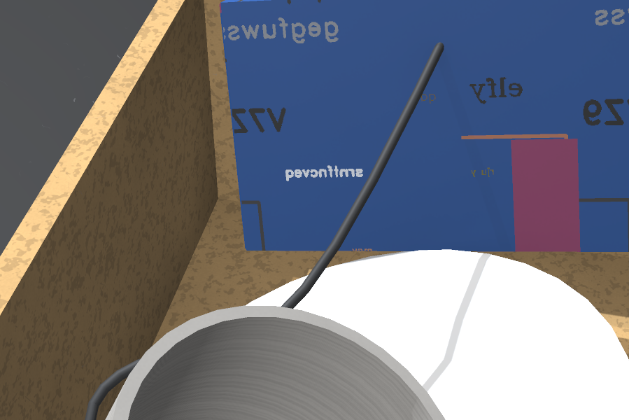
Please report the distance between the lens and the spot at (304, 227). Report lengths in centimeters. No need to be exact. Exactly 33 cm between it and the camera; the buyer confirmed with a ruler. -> Along the camera's viewing axis, the spot at (304, 227) is 33 cm out.
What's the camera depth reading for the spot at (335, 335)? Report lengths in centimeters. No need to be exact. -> The depth at the spot at (335, 335) is 21 cm.
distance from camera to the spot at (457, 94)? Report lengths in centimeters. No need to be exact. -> The depth of the spot at (457, 94) is 31 cm.
